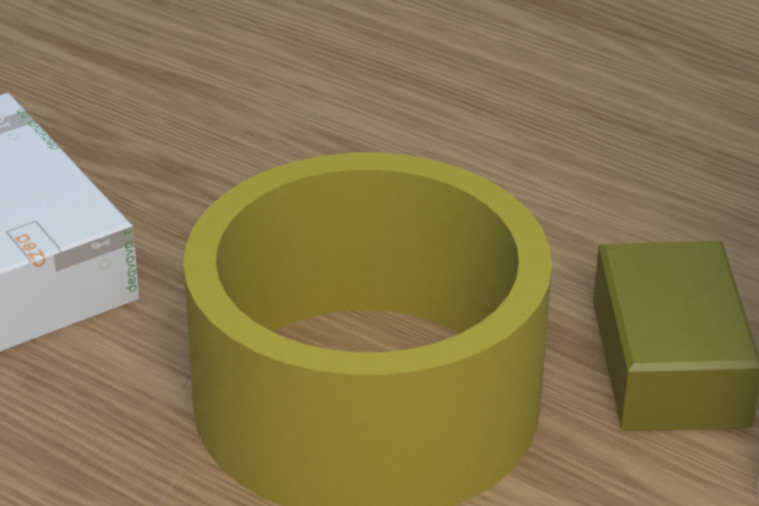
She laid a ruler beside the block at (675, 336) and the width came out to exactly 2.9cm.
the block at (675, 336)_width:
2.9cm
